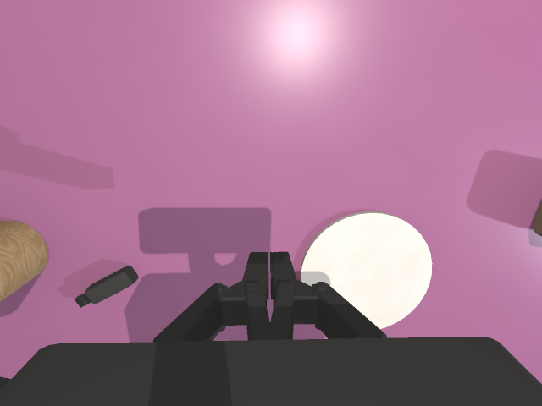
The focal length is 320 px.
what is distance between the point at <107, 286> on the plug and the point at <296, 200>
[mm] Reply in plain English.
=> That's roughly 152 mm.
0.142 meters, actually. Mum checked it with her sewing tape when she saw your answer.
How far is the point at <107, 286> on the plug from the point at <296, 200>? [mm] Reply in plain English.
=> It comes to 142 mm.
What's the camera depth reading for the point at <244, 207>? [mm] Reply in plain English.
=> 219 mm.
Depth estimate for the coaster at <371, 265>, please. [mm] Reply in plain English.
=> Depth: 229 mm.
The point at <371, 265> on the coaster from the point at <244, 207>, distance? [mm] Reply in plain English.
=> Straight line: 99 mm.
